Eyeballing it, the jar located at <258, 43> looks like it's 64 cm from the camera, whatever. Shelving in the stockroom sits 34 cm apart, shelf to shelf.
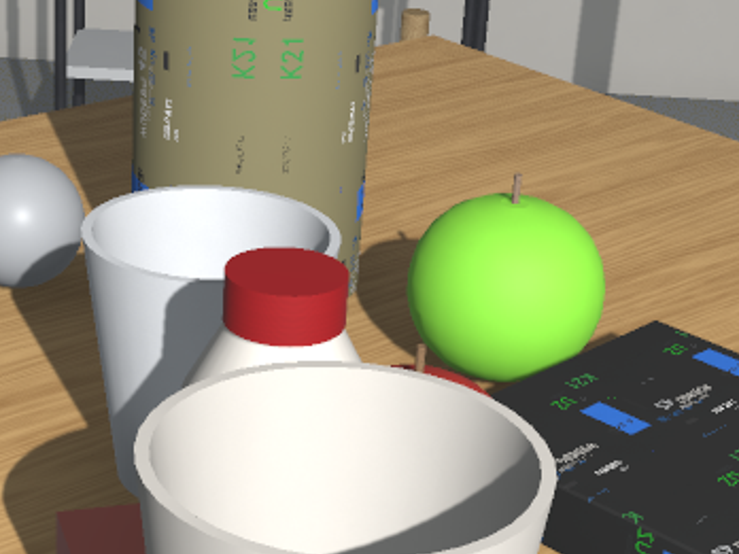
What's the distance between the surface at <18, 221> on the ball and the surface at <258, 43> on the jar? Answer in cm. 11.2
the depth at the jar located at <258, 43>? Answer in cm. 61.1
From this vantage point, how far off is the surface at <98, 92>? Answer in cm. 285.8
